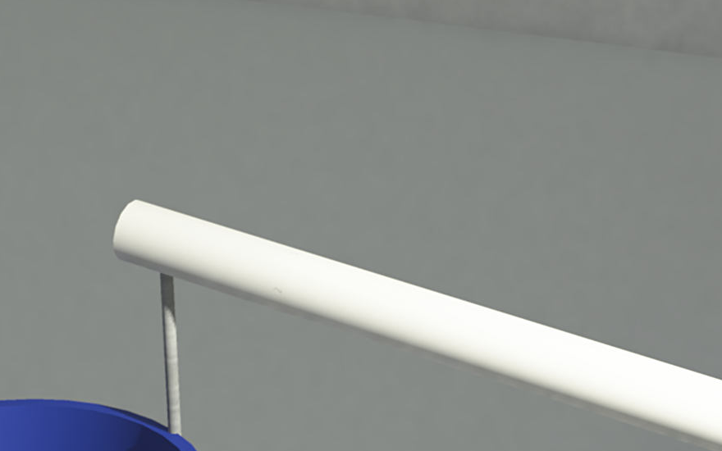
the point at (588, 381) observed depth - 0.373 meters
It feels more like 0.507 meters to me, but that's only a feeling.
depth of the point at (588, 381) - 0.373 meters
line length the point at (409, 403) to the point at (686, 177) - 0.912 meters
